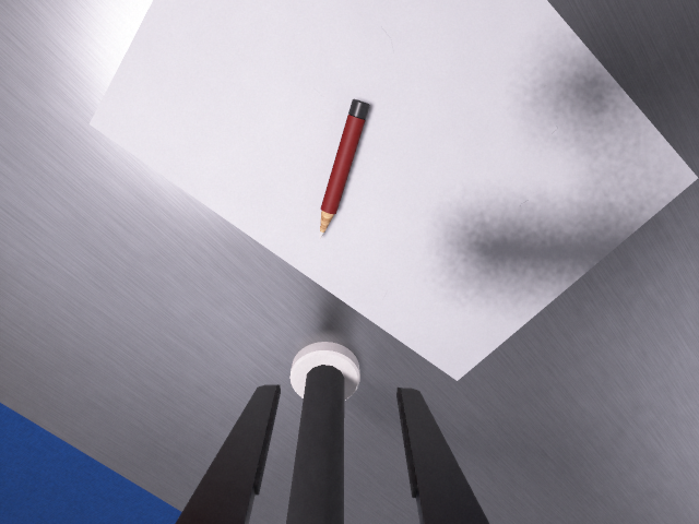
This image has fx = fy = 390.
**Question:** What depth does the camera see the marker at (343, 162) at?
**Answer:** 391 mm

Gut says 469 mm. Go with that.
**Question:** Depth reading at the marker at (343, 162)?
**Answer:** 391 mm

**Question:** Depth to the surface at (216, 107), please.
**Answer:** 386 mm

